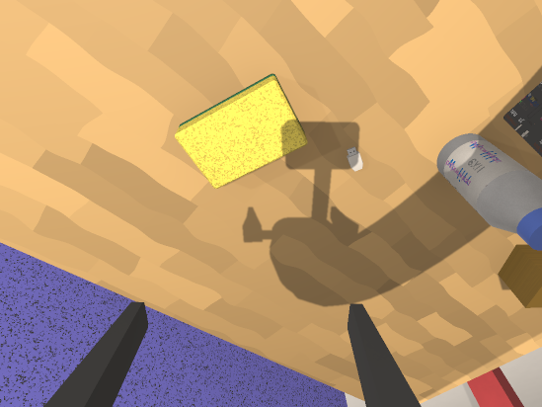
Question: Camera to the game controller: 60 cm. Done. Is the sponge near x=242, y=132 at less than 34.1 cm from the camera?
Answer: Yes.

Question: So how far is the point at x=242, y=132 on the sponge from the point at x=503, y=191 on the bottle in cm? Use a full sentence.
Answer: From the point at x=242, y=132 on the sponge to the point at x=503, y=191 on the bottle it is 20.9 cm.

